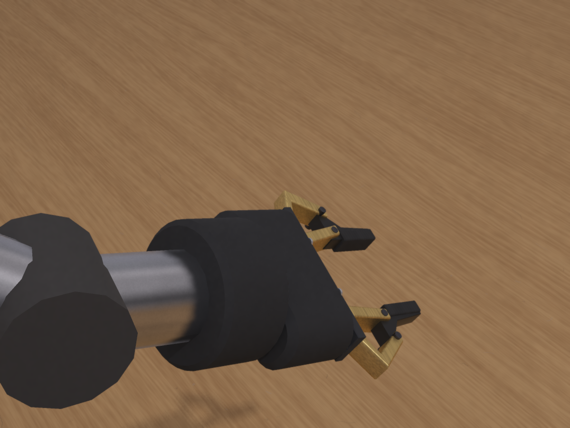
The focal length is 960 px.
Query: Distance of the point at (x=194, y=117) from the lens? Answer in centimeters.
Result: 148 centimeters
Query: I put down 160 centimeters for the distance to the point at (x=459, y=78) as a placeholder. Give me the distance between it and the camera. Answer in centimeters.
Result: 161 centimeters
